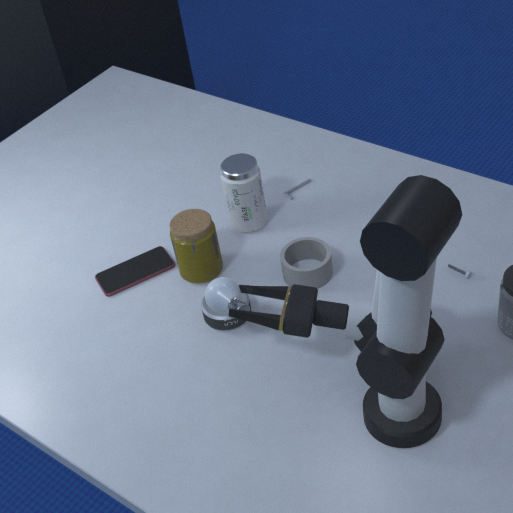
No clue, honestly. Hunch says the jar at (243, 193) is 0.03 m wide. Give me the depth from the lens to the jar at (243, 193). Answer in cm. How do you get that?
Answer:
Physical span ≈ 7.3 cm
Edge pixels: (225, 196), (263, 189)
Span in the image = sqrt((263 - 225)^2 + (196 - 189)^2) = 39 px
Focal length ≈ 860 px
Depth = focal length * physical span / span in the image = 860 * 7.3 / 39 = 161.0 cm
